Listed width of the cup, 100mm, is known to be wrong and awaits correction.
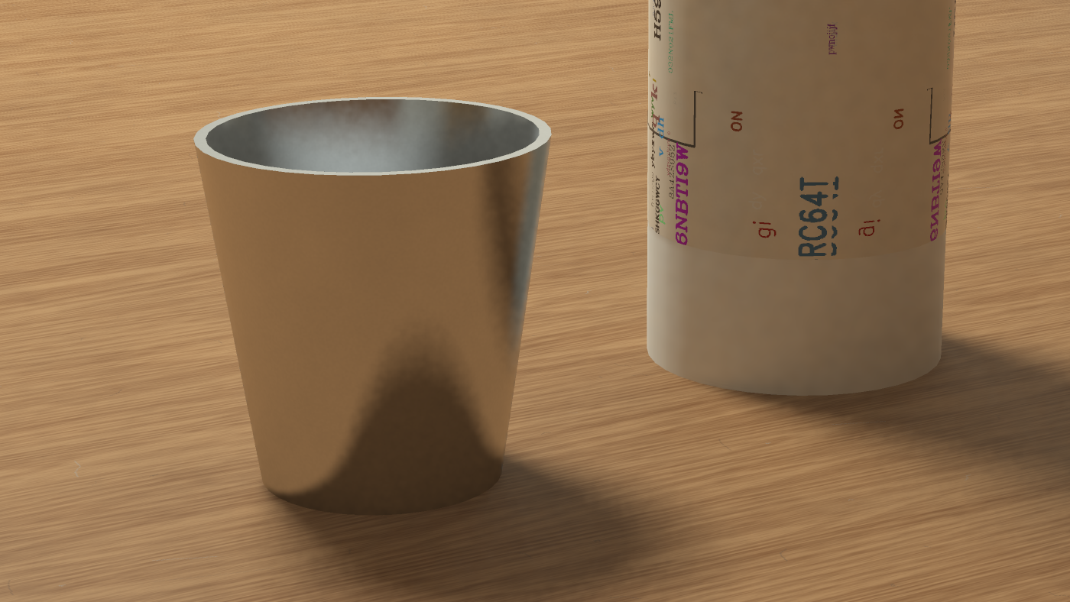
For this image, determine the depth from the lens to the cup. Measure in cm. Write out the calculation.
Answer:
Actual span ~ 7.4 cm
Edges: (227, 306), (526, 306)
Span in pixels = 526 - 227 = 299 px
Focal length ~ 2490 px
Depth = focal length * actual span / span in pixels = 2490 * 7.4 / 299 = 61.6 cm
